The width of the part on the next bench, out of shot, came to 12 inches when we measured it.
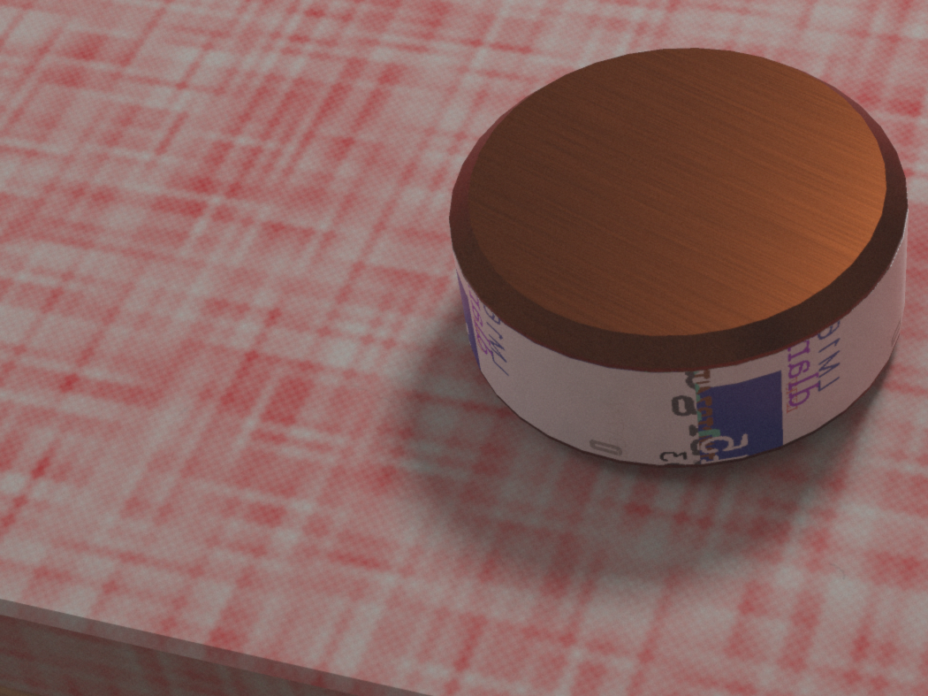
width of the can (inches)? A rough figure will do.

My estimate is 3 inches.

